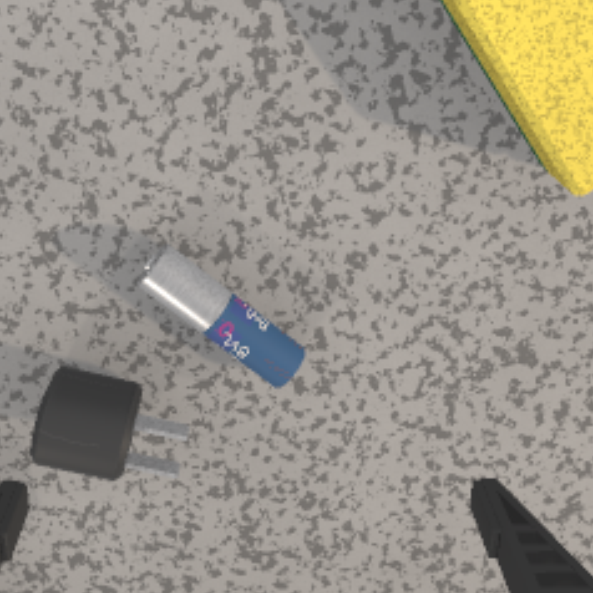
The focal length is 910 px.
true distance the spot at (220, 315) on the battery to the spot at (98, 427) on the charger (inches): 1.8
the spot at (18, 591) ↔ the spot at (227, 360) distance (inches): 4.4
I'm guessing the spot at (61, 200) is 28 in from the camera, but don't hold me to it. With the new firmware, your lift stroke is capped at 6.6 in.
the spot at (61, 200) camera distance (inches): 9.8
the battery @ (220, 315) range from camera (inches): 9.8
